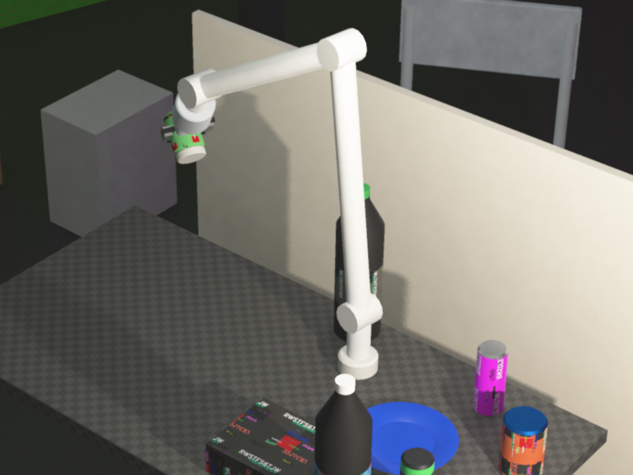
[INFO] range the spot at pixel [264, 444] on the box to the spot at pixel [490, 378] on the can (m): 0.41
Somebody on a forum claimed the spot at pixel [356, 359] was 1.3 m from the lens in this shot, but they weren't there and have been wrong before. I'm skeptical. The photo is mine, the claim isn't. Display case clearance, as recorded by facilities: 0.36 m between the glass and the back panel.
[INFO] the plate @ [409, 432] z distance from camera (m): 2.96
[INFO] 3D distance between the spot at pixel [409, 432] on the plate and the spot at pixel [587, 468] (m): 0.54
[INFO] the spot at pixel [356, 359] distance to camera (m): 3.07
